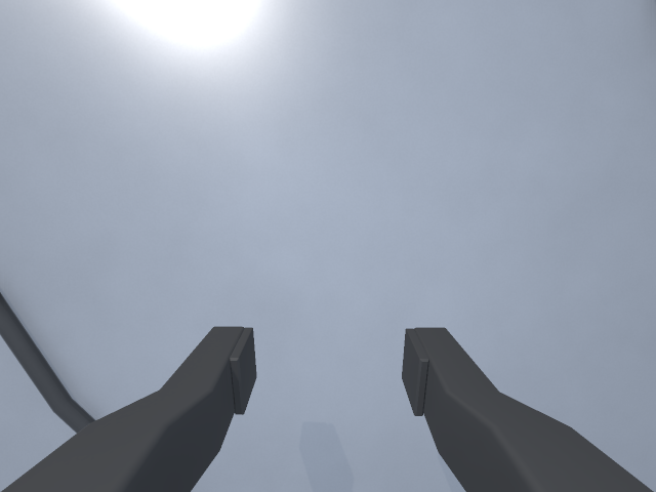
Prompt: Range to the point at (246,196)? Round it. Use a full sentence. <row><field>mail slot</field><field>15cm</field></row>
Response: The distance from the camera to the point at (246,196) is 12cm.

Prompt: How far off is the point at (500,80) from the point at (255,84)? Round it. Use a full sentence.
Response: The straight-line distance between the point at (255,84) and the point at (500,80) is 10cm.

